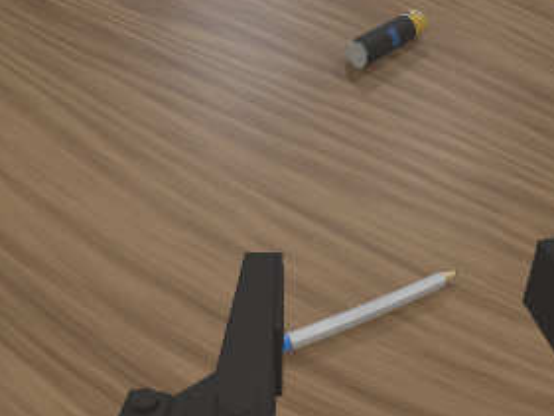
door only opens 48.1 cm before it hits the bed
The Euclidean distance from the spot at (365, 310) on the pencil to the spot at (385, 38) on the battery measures 16.7 cm.
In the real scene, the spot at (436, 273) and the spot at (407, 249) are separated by 1.8 cm, point to point.
